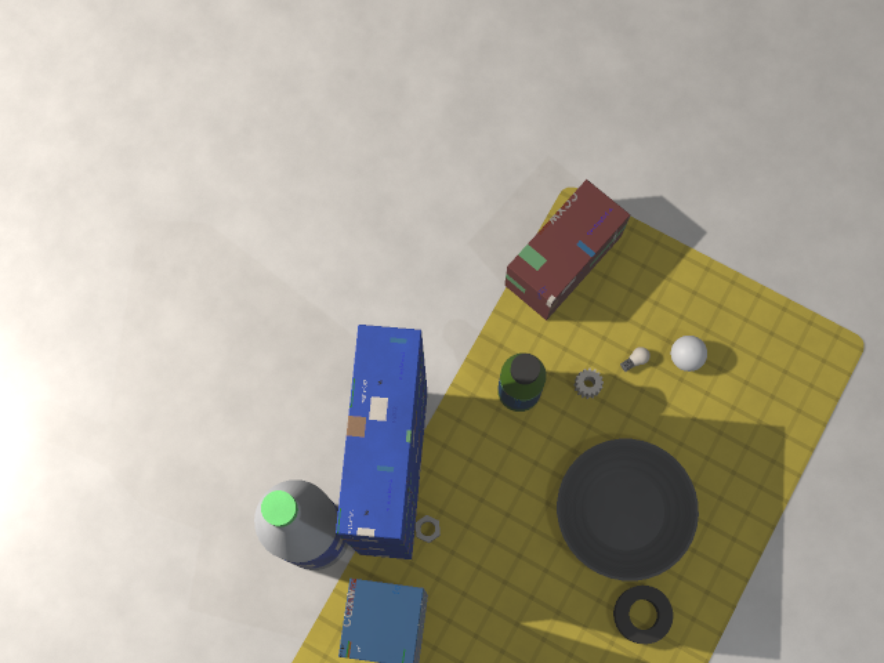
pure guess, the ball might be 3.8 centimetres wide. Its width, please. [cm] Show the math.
Depth: about 139.1 cm
Endpoints: (671, 353), (706, 353)
Size in the image = 706 - 671 = 35 px
Focal length: about 1270 px
Actual size = depth * size in the image / focal length = 139.1 * 35 / 1270 = 3.8 cm
